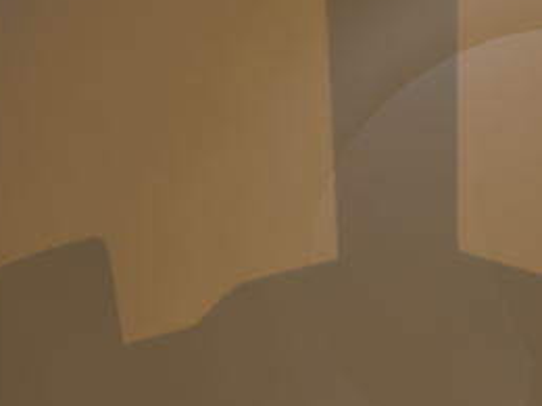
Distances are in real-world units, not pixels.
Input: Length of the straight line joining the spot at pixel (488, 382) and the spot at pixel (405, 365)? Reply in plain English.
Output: 0.014 m or so.
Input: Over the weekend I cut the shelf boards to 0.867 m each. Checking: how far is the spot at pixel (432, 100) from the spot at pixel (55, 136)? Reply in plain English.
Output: Estimated: 0.055 m.
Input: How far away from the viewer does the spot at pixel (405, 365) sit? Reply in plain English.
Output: About 0.203 m.
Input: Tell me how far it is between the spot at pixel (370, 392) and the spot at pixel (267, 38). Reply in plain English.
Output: Close to 0.064 m.
